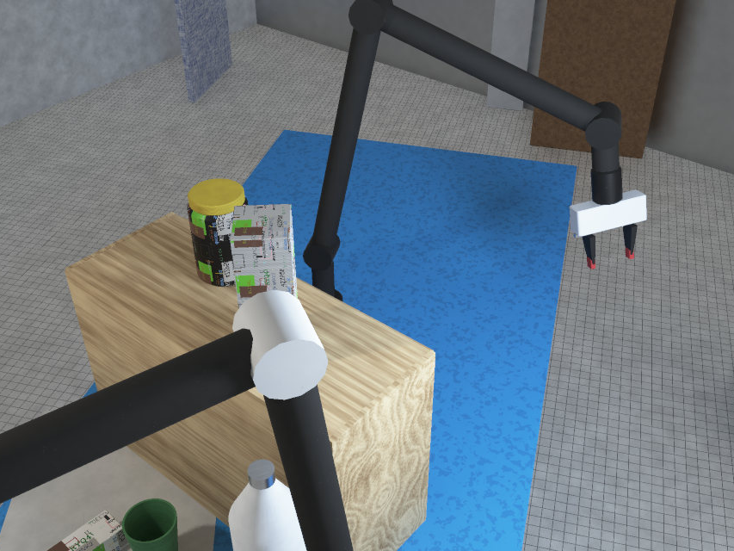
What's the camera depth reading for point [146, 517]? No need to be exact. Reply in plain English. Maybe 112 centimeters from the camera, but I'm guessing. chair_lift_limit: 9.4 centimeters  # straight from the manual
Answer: Somewhere near 119 centimeters.
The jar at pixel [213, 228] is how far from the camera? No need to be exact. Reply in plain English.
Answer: 111 centimeters from the camera.
